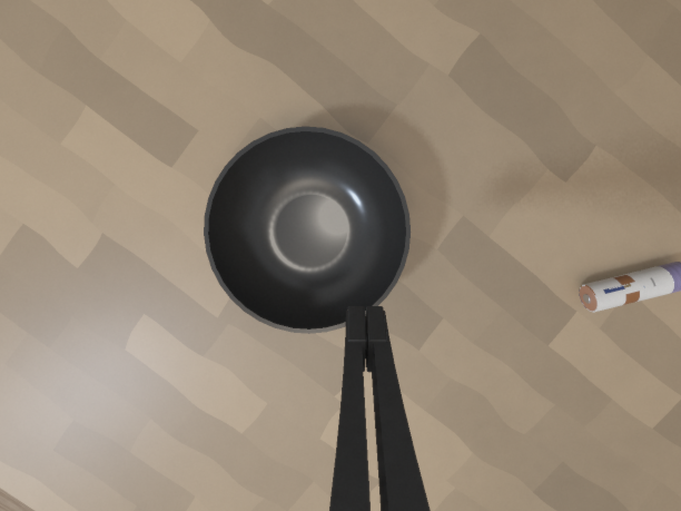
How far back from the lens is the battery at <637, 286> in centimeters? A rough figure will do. 26 cm
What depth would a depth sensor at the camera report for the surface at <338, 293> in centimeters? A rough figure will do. 27 cm
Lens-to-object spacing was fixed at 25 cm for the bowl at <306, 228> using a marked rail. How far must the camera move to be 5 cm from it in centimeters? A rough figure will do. 20 cm
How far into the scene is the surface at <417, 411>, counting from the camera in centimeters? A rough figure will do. 27 cm
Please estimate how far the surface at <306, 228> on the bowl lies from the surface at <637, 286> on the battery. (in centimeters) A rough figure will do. 22 cm
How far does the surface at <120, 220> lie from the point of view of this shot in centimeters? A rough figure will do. 25 cm
